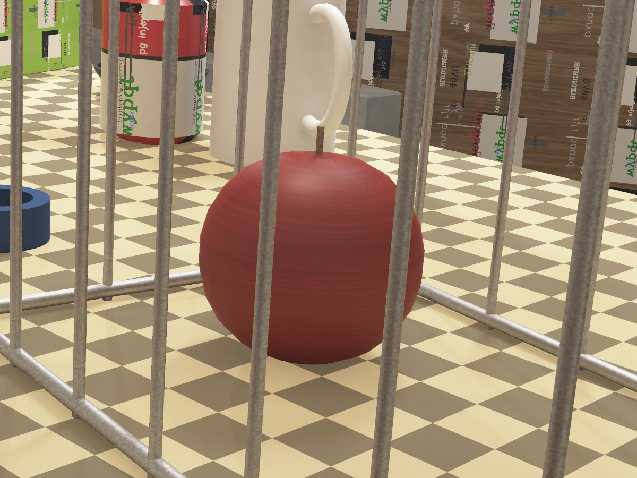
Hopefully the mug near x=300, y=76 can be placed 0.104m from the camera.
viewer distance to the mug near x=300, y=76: 0.723m
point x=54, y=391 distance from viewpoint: 0.393m
